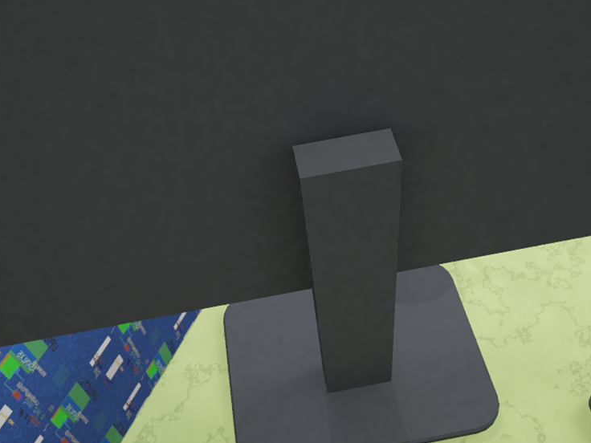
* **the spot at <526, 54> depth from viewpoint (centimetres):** 33.4
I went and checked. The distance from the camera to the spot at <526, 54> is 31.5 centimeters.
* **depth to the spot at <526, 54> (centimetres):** 31.5
